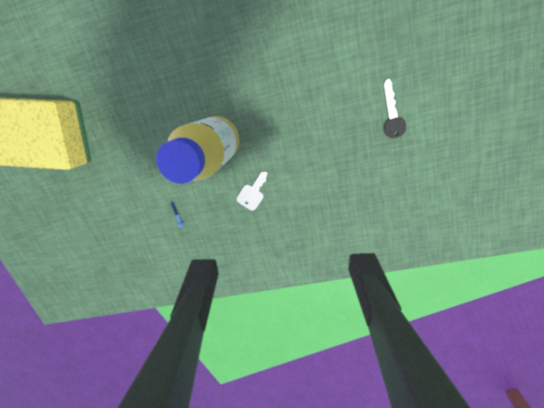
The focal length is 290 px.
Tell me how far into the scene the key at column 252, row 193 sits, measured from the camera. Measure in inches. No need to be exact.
~12 in
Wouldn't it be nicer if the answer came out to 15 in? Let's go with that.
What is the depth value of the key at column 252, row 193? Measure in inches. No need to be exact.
~12 in
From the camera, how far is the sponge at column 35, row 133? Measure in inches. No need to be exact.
~11 in
